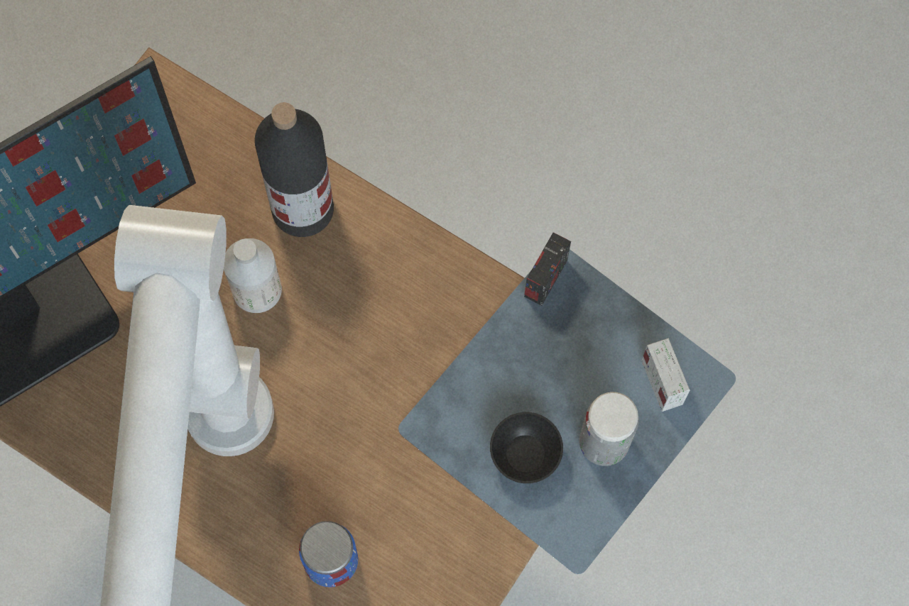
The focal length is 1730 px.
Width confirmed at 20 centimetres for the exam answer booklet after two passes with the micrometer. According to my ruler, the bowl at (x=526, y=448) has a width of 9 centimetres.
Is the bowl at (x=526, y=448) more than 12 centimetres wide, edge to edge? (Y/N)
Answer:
N.
